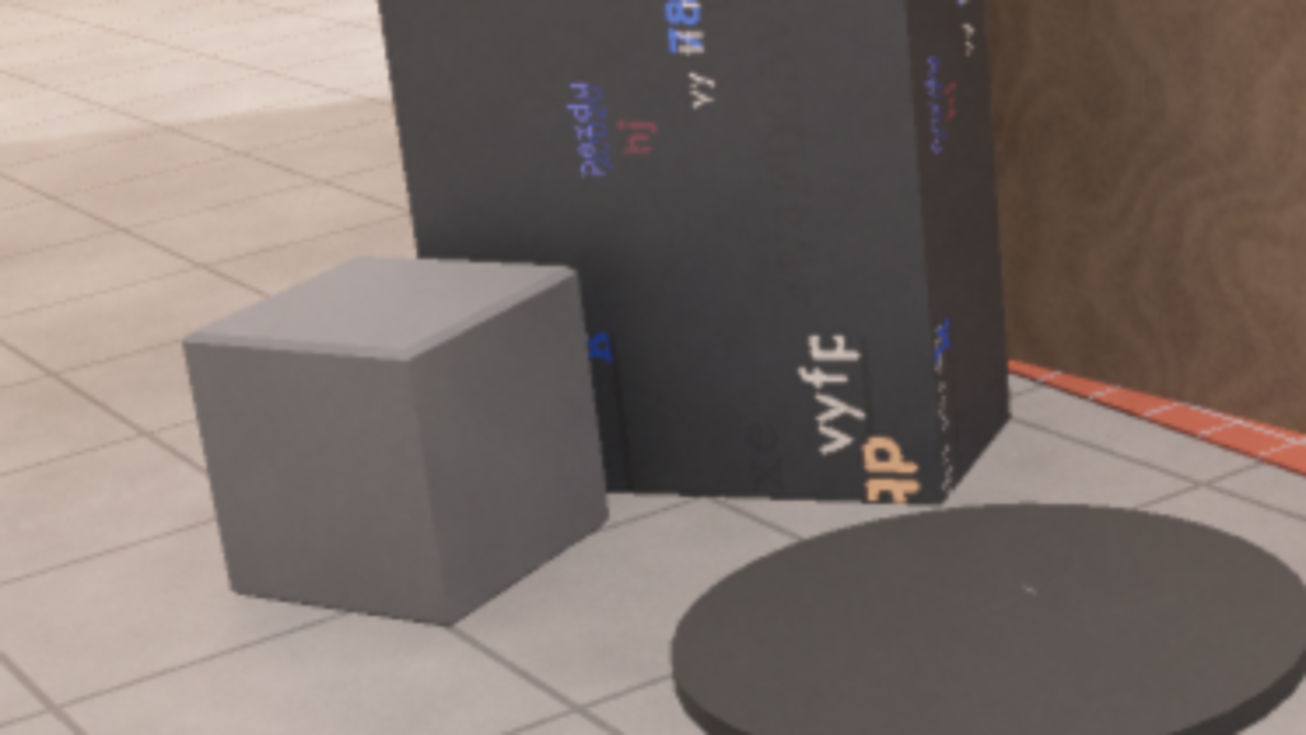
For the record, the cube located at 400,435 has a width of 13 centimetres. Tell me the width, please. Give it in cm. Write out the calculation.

Real span ≈ 13.0 cm (from the question)
There's nothing to calculate: the width is 13.0 cm.
